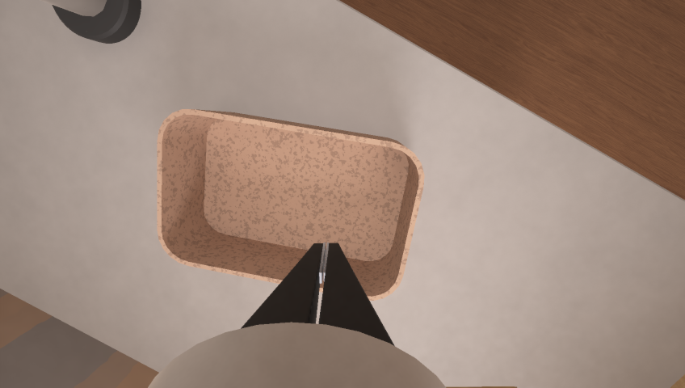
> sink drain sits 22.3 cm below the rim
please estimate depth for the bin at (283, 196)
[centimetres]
approximately 35.2cm
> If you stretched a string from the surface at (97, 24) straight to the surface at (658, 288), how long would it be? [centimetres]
approximately 67.8cm
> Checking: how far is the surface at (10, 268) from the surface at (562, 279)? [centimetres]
approximately 73cm
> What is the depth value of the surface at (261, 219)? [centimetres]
approximately 36.2cm
